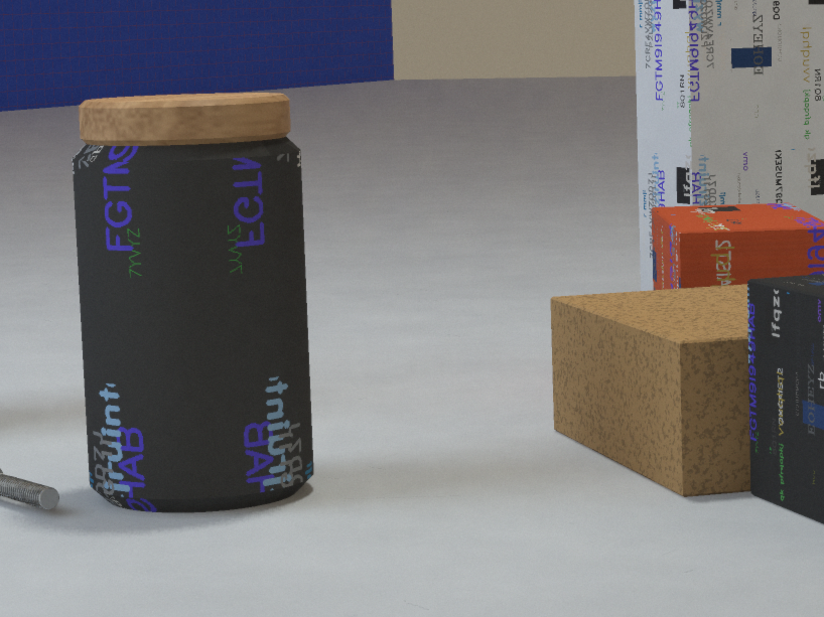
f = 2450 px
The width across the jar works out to 7.9 cm.
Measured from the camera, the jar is 83.2 cm away.
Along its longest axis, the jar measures 14.3 cm.
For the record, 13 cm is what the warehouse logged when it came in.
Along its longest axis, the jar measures 13 cm.
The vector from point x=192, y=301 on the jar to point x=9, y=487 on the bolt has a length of 9.1 cm.
